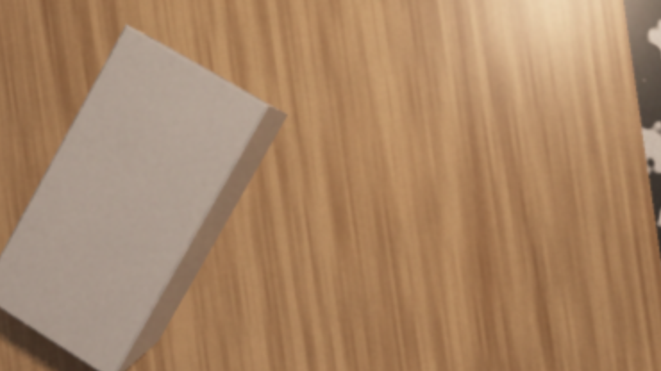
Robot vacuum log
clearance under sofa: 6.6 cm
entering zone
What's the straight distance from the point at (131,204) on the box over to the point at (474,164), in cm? The 3D distance between the point at (131,204) on the box and the point at (474,164) comes to 10.6 cm.
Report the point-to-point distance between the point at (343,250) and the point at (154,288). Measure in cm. The straight-line distance between the point at (343,250) and the point at (154,288) is 6.8 cm.
